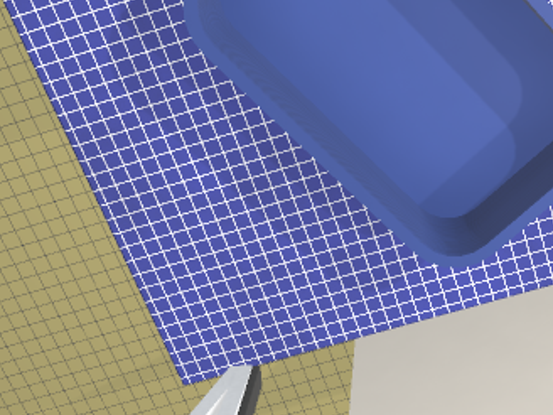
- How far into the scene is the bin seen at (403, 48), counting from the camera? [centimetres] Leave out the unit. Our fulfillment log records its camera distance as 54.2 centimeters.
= 54.2
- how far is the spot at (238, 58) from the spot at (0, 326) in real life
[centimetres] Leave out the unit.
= 159.1
